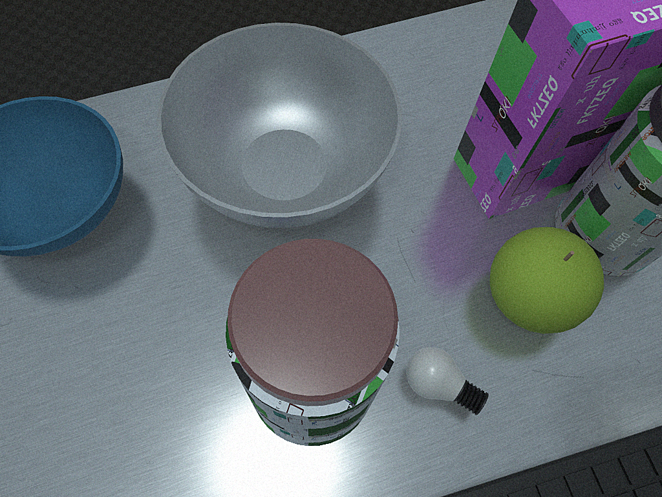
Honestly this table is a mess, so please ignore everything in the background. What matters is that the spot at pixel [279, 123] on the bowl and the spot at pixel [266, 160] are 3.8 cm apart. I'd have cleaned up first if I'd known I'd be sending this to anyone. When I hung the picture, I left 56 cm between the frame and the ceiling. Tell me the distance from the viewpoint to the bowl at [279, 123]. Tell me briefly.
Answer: 46.2 cm from the camera.
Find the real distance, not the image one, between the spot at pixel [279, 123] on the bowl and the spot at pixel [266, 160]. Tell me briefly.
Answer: Straight line: 3.8 cm.
